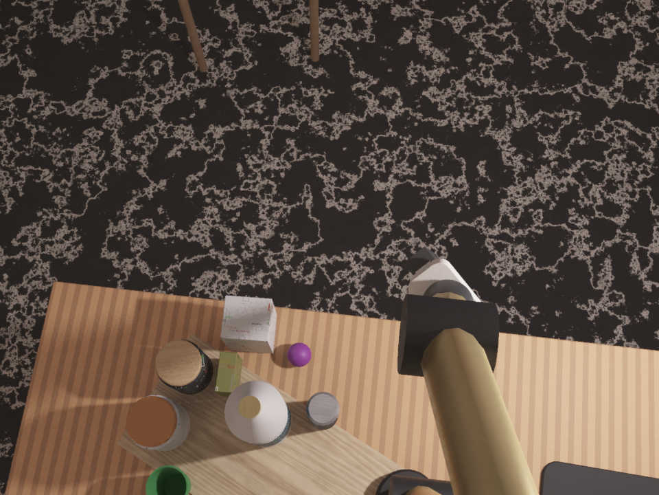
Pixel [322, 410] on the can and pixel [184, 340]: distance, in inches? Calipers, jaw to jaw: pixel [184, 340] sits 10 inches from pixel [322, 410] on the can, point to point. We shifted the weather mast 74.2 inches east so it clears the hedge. 10
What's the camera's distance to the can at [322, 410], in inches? 46.2
